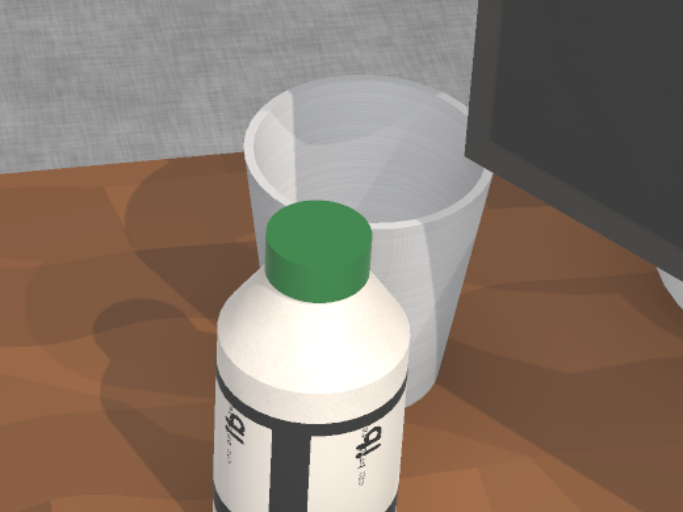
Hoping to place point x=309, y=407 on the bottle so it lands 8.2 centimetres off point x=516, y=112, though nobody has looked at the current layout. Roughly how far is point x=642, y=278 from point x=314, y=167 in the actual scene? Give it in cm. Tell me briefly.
Around 12.8 centimetres.

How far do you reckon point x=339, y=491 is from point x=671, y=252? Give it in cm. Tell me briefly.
13 centimetres or so.

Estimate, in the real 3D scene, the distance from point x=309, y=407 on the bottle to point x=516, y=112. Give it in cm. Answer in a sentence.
It's about 10.3 centimetres.

